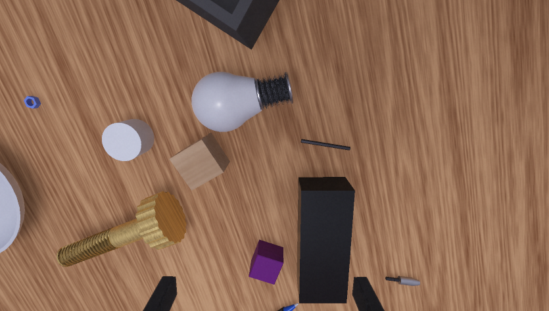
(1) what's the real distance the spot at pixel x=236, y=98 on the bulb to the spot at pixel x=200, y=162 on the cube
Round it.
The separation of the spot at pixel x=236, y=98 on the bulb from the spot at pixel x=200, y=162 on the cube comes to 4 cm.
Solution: 4 cm
